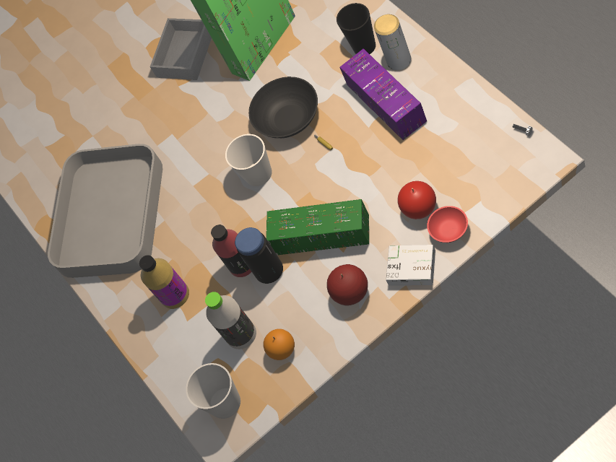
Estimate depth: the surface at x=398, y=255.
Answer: 2.32 m.
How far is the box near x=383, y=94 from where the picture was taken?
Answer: 2.46 m.
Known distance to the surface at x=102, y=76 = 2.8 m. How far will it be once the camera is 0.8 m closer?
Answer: 2 m.
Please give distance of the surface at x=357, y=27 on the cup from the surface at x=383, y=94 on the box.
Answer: 0.22 m.
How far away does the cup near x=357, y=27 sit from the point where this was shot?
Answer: 2.61 m.
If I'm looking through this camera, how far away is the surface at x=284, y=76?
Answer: 2.65 m.
